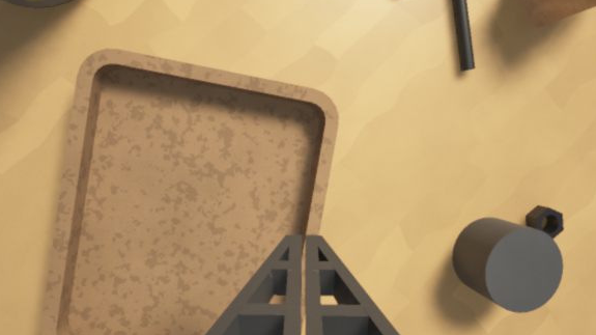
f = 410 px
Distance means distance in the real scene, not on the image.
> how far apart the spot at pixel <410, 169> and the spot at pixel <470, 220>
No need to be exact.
About 2 inches
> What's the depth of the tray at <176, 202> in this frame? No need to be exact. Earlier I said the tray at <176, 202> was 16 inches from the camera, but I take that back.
About 8 inches
